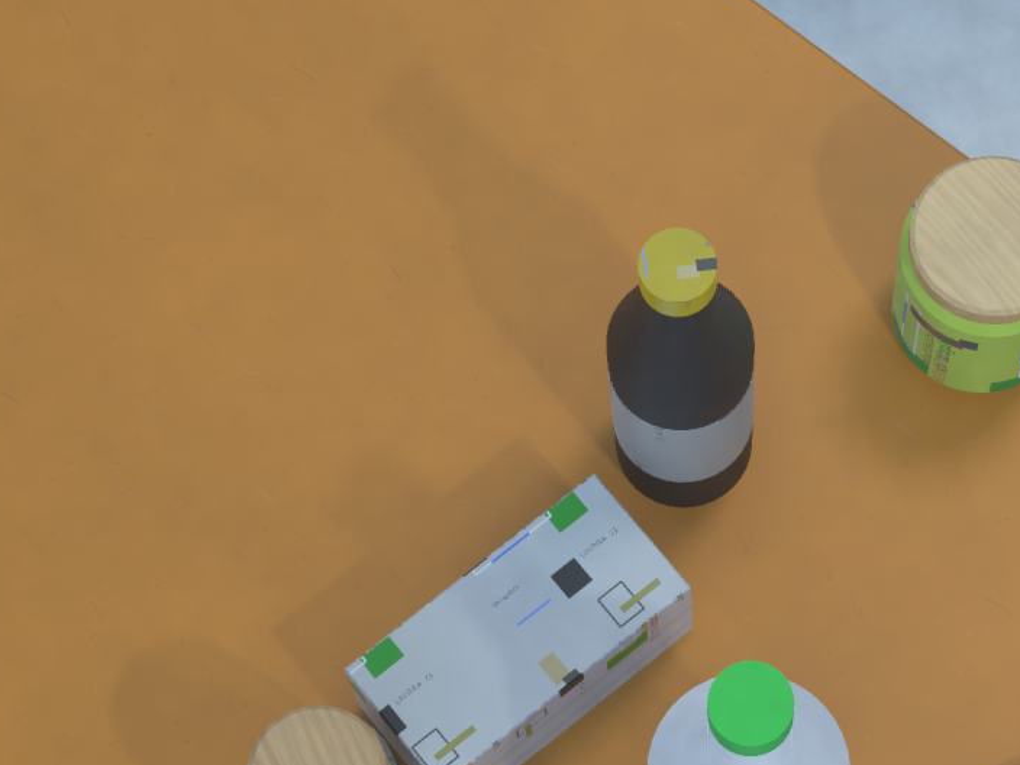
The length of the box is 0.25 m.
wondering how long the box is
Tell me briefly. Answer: 0.25 m, as you mentioned.
